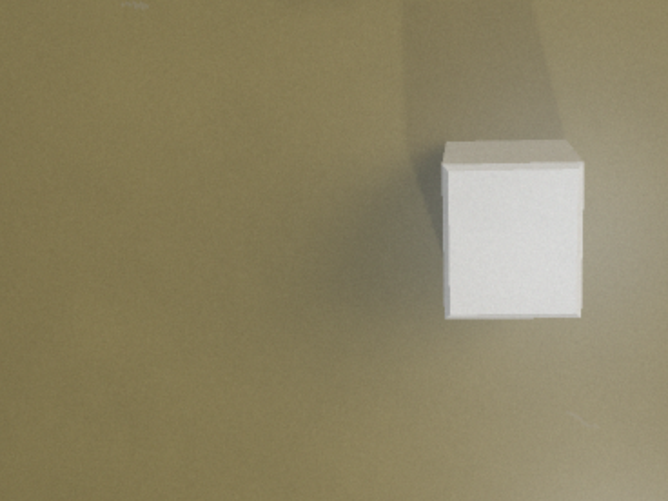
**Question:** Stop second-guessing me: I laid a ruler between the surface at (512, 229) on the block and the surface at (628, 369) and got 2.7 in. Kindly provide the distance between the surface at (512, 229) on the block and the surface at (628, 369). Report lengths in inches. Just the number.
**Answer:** 2.7

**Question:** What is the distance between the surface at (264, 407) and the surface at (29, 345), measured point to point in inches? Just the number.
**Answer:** 2.4

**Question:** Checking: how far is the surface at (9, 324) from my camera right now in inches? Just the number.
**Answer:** 10.9

